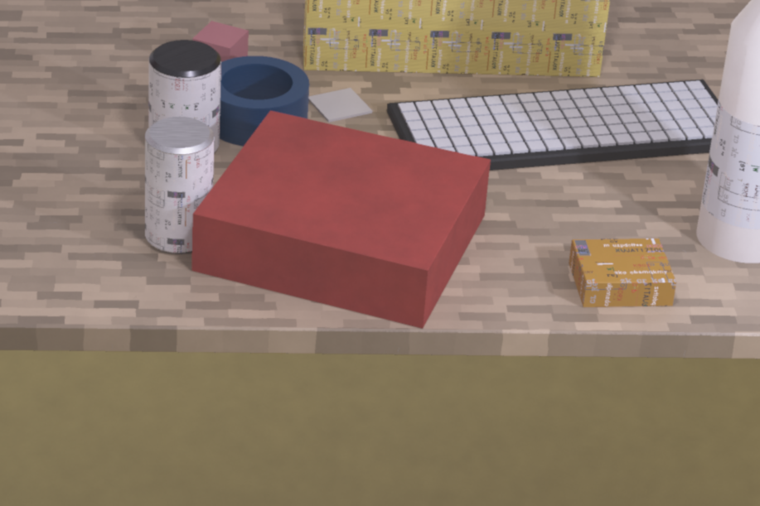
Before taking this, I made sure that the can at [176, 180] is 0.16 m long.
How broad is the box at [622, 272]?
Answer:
0.11 m.
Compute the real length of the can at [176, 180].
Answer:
0.16 m.
